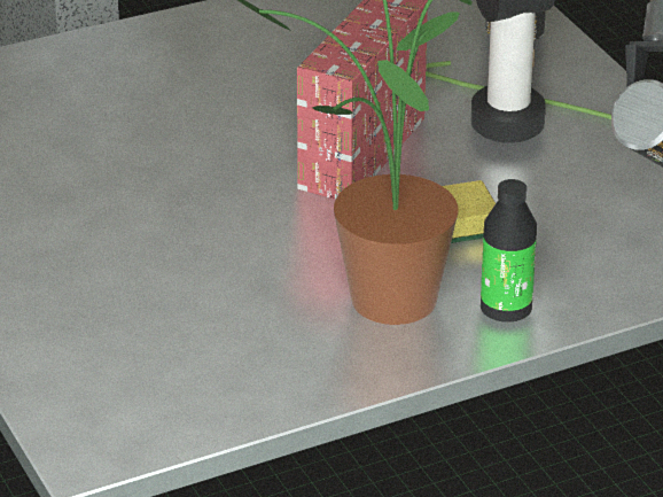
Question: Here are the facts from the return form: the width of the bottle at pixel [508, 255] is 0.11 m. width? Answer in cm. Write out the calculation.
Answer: Physical span ≈ 11.0 cm (your figure)
There's nothing to calculate: the width is 11.0 cm.
